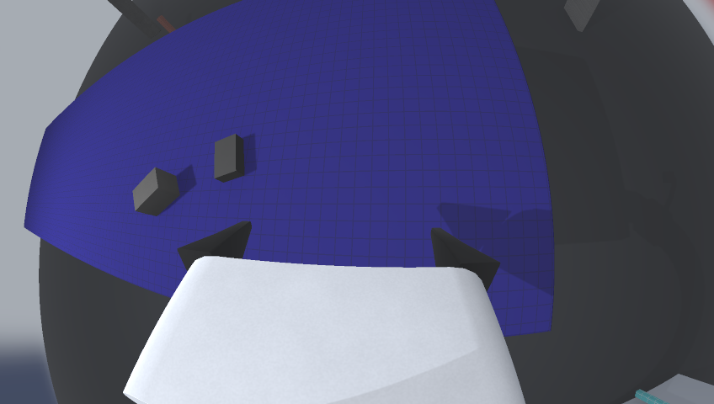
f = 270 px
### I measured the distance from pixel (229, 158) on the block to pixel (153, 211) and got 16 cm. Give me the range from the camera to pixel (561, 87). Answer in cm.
around 103.5 cm

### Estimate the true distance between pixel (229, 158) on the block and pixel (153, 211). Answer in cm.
16 cm

